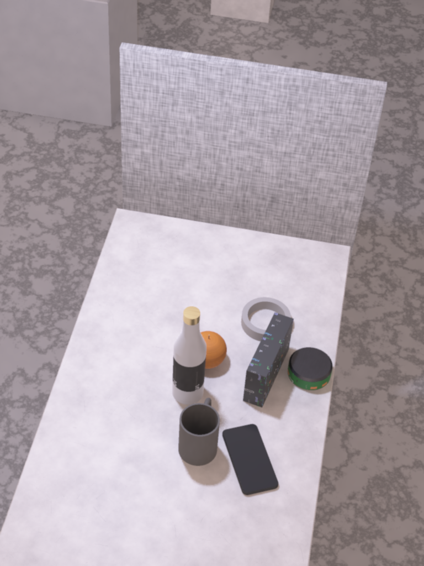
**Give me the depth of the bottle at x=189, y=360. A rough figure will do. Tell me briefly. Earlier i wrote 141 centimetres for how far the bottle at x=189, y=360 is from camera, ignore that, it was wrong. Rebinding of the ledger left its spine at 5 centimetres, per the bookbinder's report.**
Approximately 189 centimetres.

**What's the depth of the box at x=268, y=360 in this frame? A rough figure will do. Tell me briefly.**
Roughly 195 centimetres from the viewpoint.

